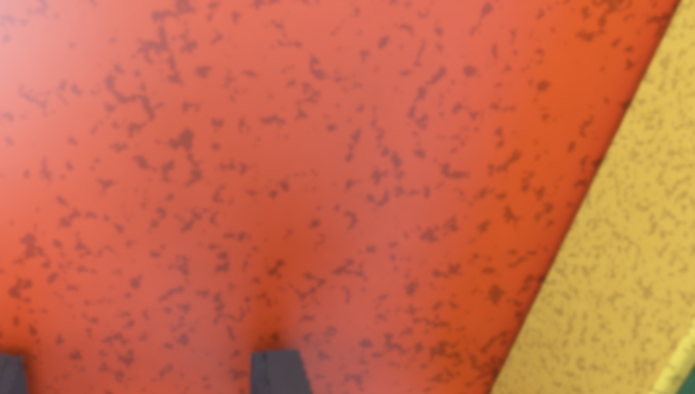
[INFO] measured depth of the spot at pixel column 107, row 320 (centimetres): 10.2
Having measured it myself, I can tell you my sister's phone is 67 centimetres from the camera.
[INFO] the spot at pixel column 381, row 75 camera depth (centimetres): 9.3
